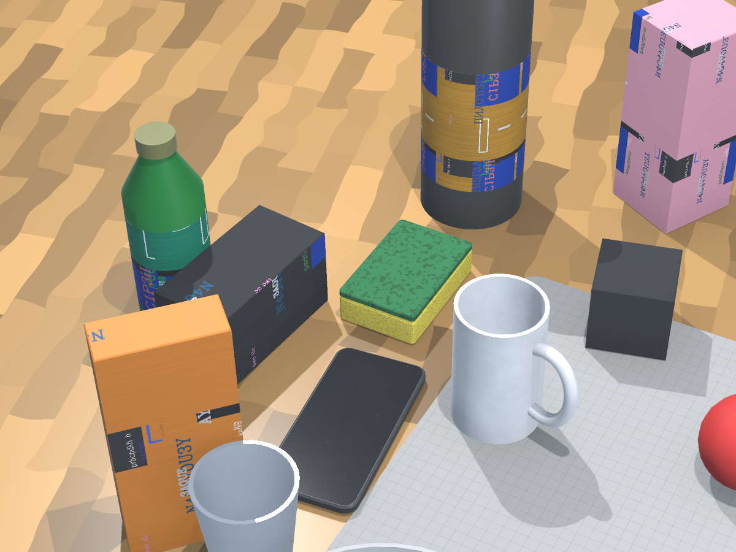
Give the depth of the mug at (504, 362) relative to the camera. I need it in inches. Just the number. 39.4
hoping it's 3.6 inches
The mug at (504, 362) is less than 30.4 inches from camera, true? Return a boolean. false
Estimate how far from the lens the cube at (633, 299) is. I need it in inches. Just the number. 42.7
